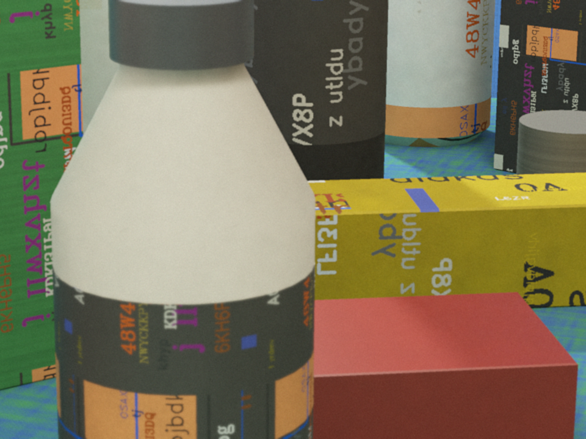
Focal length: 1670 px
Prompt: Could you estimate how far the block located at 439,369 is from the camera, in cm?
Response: 44.6 cm

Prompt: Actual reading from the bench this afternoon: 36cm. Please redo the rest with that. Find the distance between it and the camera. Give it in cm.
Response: 36 cm

